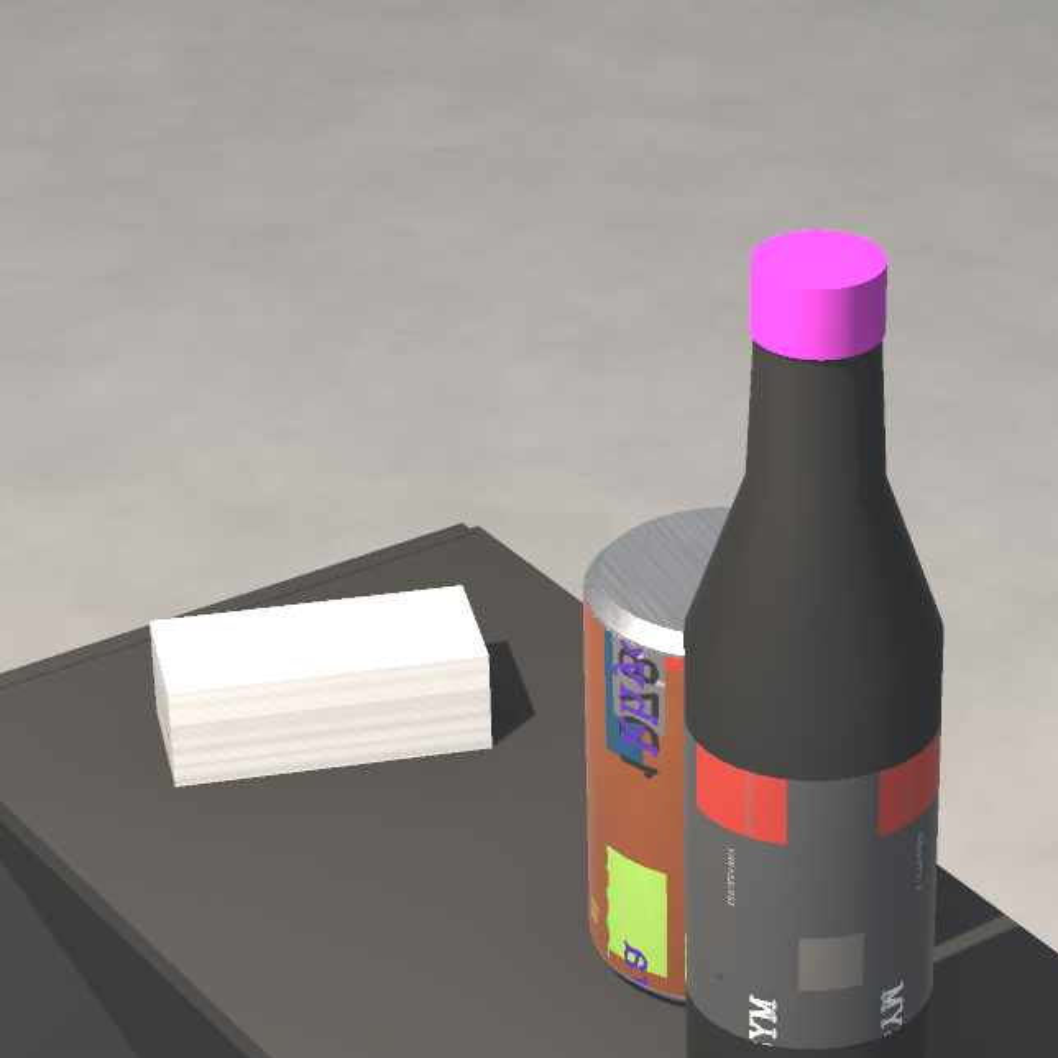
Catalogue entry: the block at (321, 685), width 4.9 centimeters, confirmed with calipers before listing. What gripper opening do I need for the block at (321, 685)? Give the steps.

Physical size = 4.9 cm, as given
So the width is 4.9 cm.
